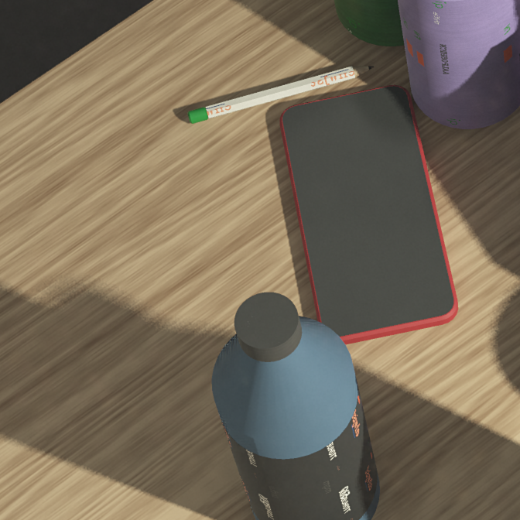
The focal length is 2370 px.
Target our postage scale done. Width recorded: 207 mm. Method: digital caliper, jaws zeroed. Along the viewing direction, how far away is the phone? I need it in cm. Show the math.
Real span ≈ 7.7 cm
Endpoints: (300, 228), (434, 201)
Span in pixels = √((434 − 300)² + (228 − 201)²) = 137 px
Distance from the camera = focal length × real span / span in pixels = 2370 × 7.7 / 137 = 133.2 cm
